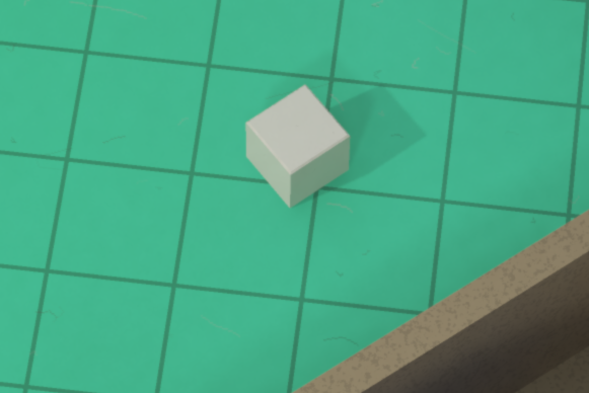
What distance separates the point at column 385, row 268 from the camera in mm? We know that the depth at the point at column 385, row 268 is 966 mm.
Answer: 966
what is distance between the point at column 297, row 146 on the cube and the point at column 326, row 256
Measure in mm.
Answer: 36
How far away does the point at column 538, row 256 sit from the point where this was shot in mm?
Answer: 884
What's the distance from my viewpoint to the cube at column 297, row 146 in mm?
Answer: 960
